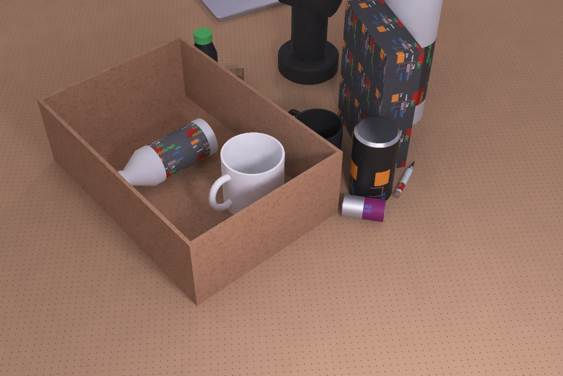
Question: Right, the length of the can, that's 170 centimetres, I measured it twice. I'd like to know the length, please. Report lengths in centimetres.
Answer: It looks closer to 11.9 centimetres, so I'd double-check that 170 centimetres.

